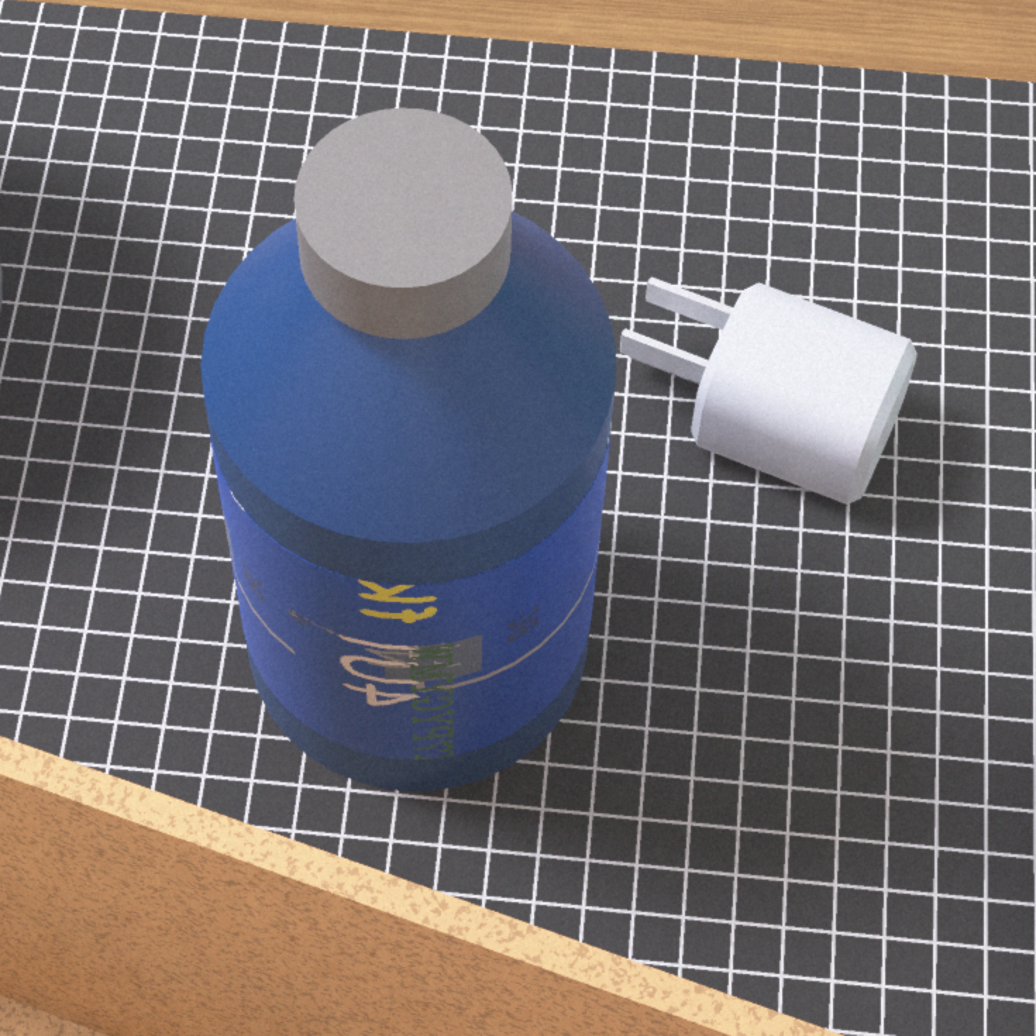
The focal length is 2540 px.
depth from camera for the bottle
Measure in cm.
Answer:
36.4
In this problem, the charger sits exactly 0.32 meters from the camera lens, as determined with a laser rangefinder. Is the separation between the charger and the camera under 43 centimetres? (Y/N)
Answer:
Y.
